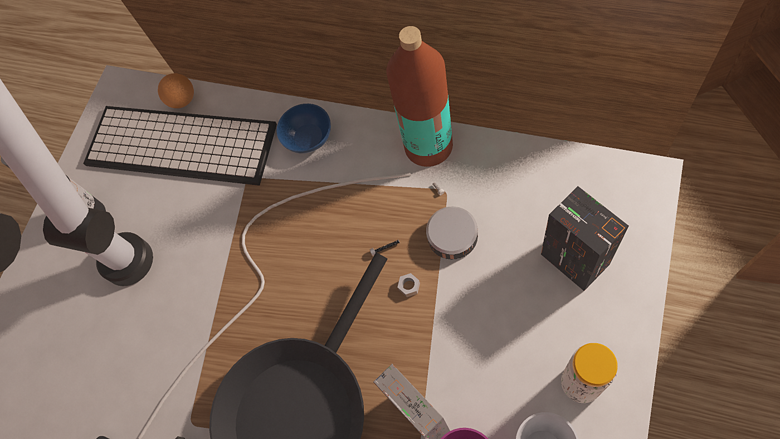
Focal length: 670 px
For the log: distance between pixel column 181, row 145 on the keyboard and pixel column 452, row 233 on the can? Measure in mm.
545mm.

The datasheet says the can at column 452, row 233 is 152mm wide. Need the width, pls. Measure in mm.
152mm.

